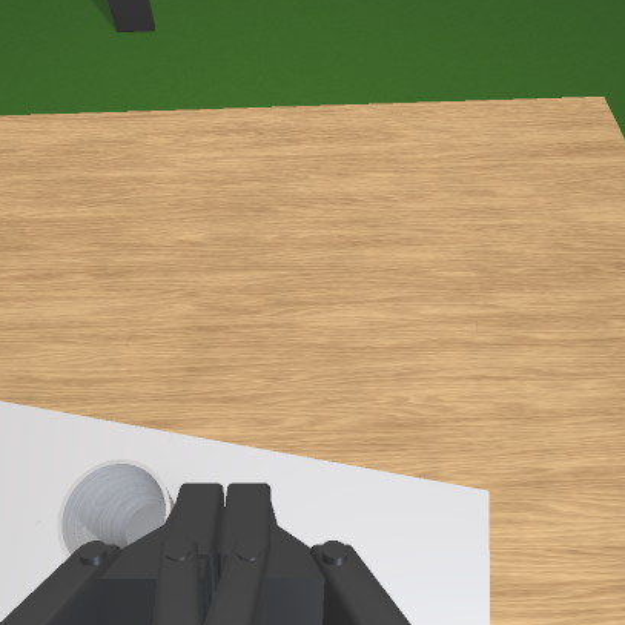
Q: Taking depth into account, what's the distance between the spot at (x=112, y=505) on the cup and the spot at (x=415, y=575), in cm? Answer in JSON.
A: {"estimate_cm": 24.8}
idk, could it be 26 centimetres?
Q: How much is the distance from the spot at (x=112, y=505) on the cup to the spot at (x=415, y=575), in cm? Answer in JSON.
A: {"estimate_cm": 24.8}
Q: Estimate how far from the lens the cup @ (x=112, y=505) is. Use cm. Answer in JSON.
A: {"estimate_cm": 34.8}
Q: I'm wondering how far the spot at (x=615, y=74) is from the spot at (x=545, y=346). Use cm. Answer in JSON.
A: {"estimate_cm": 212.3}
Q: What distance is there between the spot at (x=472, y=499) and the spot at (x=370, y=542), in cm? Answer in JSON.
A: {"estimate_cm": 9.7}
